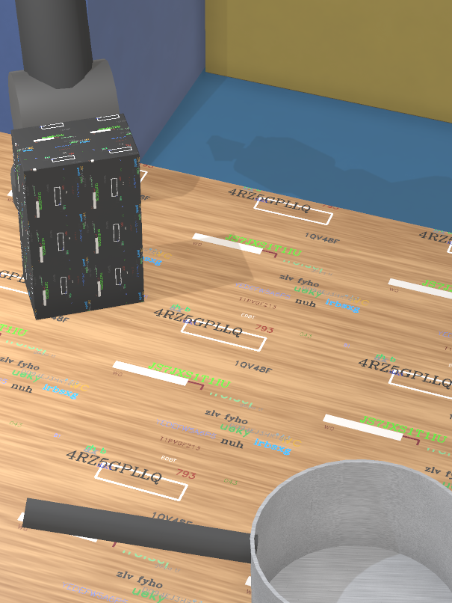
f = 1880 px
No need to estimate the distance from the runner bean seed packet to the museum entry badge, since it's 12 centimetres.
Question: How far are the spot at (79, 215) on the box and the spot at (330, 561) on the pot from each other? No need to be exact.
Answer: around 39 centimetres

